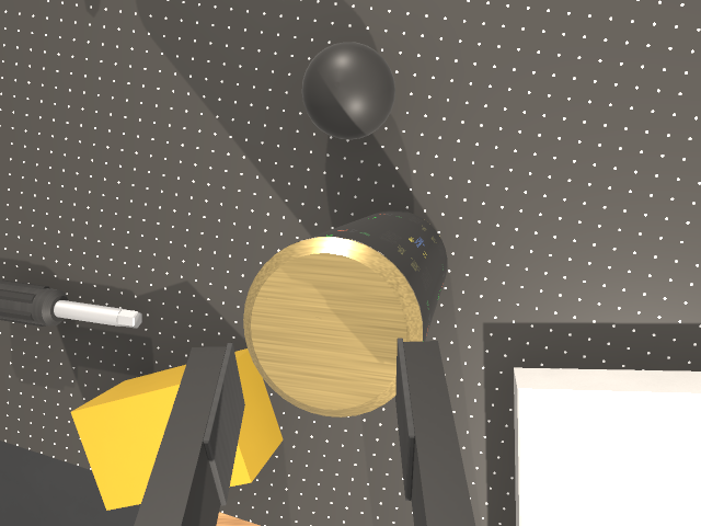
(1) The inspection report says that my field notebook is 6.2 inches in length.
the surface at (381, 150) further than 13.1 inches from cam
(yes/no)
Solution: No
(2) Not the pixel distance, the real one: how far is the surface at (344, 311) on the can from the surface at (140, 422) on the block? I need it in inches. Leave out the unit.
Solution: 6.9
